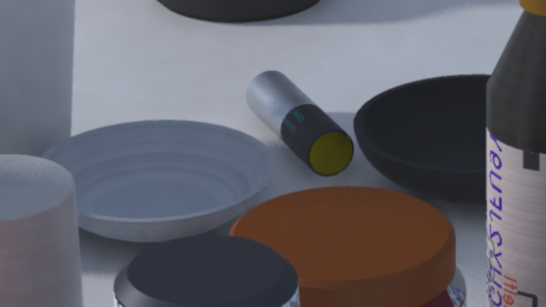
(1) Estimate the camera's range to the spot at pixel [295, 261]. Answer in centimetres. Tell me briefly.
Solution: The spot at pixel [295, 261] sits 92 cm from the camera.
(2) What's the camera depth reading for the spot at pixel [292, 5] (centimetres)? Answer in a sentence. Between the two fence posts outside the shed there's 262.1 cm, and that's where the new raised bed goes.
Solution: The z-distance from the camera to the spot at pixel [292, 5] is 138.2 cm.
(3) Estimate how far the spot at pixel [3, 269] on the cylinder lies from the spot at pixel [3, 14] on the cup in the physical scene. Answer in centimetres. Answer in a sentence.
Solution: Measured in 3D, the distance from the spot at pixel [3, 14] on the cup to the spot at pixel [3, 269] on the cylinder is 16.9 cm.
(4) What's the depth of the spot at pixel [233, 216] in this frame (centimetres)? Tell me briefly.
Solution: The depth of the spot at pixel [233, 216] is 116.2 cm.
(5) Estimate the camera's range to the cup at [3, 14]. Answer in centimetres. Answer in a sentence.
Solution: The distance from the camera to the cup at [3, 14] is 118.5 cm.
